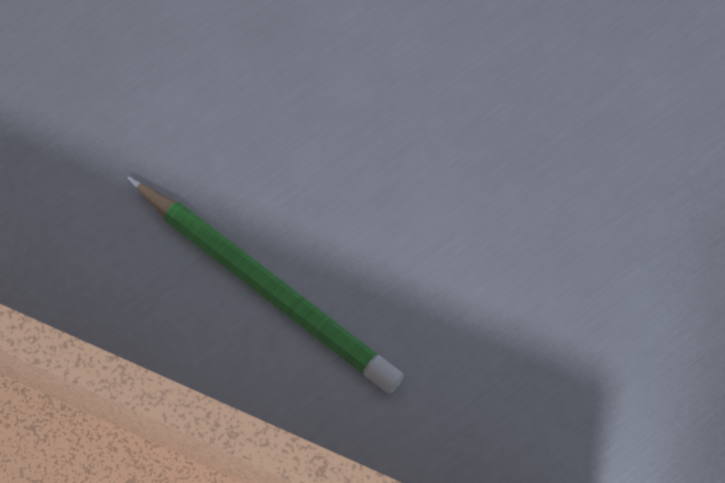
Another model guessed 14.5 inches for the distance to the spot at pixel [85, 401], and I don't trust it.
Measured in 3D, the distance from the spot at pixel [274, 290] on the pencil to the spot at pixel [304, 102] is 3.3 inches.
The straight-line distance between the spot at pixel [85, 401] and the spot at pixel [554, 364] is 7.3 inches.
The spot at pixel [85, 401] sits 19.6 inches from the camera.
